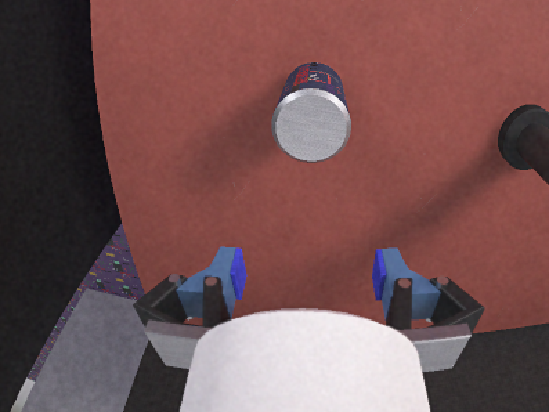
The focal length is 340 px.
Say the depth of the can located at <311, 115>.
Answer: roughly 265mm
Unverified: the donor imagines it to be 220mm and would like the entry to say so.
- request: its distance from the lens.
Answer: roughly 265mm
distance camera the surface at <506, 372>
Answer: roughly 552mm
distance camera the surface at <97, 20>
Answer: roughly 348mm
